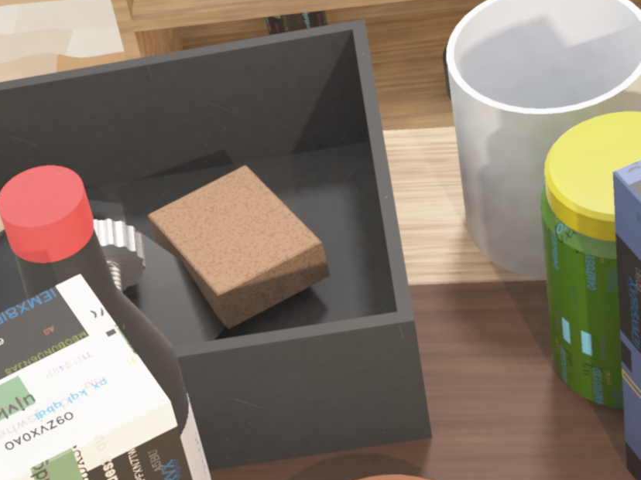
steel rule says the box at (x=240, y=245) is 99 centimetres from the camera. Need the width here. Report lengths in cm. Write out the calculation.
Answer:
Depth = 99.0 cm, as given
Edges: (189, 271), (295, 215)
Size in the image = √((295 - 189)² + (271 - 215)²) = 120 px
Focal length ≈ 2040 px
Physical size = depth · size in the image / focal length = 99.0 · 120 / 2040 = 5.8 cm
